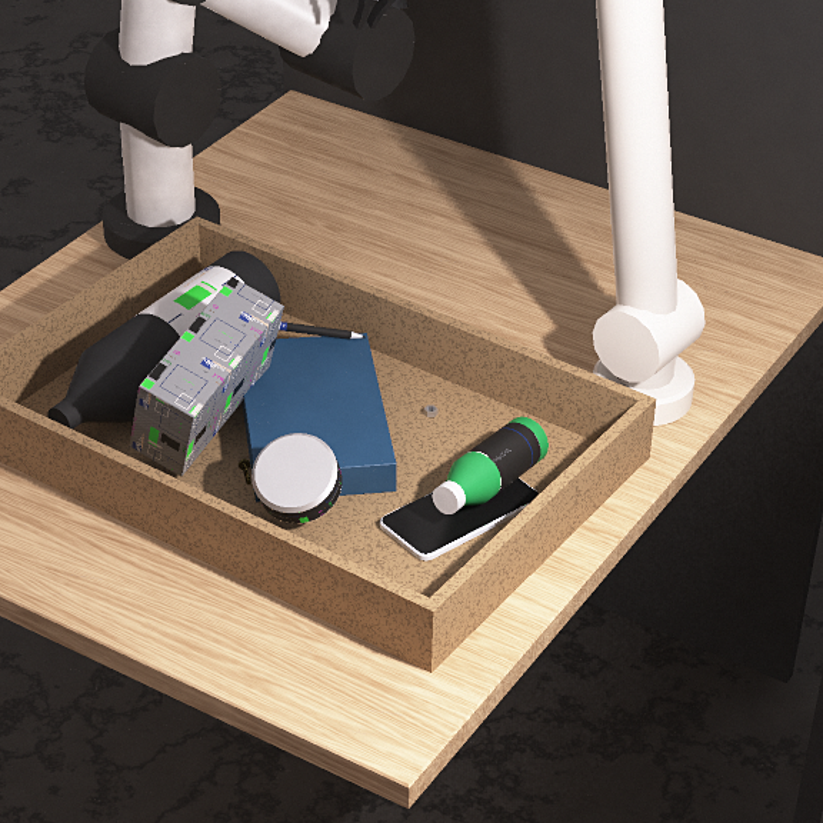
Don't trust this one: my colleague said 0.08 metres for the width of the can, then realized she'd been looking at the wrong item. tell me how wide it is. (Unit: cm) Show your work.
Distance ~ 199.8 cm
Edges: (259, 497), (335, 459)
Span in the image = sqrt((335 - 259)**2 + (497 - 459)**2) = 85 px
Focal length ~ 2060 px
Real span = distance * span in the image / focal length = 199.8 * 85 / 2060 = 8.2 cm
